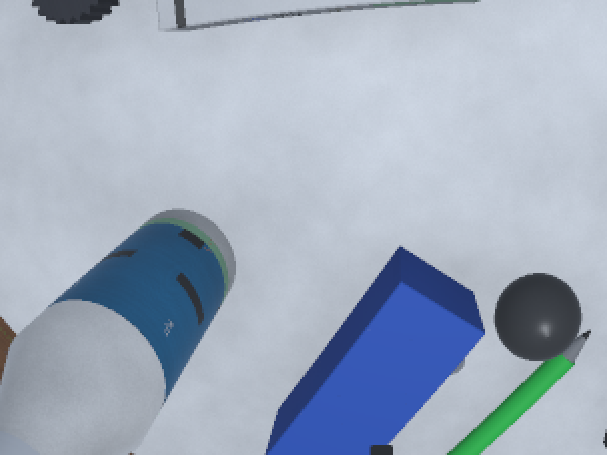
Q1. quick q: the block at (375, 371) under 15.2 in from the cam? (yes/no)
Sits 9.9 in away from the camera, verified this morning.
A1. Yes

